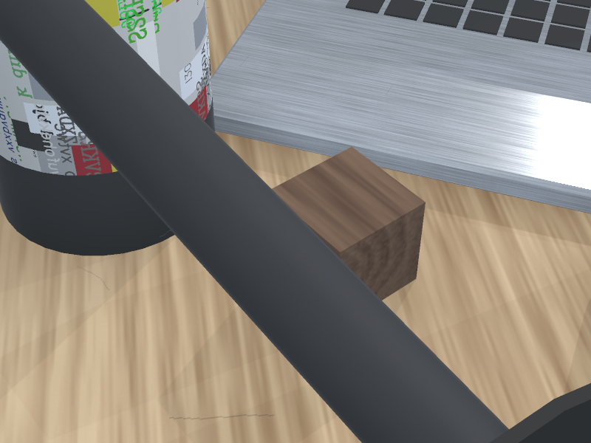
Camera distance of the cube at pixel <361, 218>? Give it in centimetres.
32.7 centimetres

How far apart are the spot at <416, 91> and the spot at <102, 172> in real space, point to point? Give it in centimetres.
15 centimetres

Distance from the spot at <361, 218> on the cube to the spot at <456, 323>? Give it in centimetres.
5.3 centimetres

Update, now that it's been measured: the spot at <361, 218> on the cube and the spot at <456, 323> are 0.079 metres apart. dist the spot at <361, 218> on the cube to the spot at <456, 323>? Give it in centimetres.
7.9 centimetres

